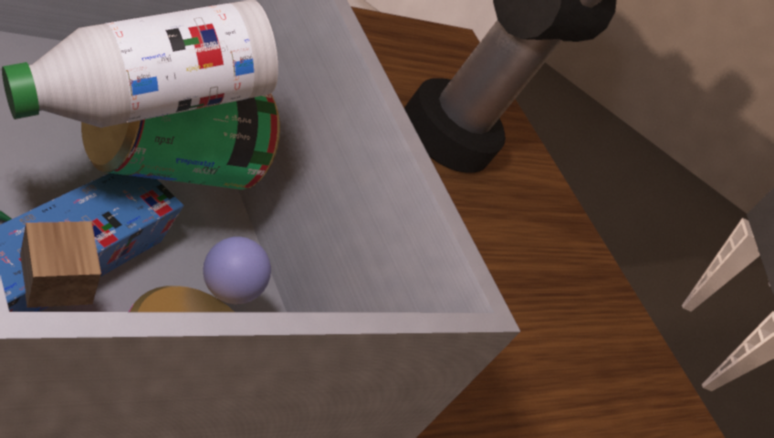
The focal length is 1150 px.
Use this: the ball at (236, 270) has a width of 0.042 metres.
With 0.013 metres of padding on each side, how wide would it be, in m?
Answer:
0.068 metres.
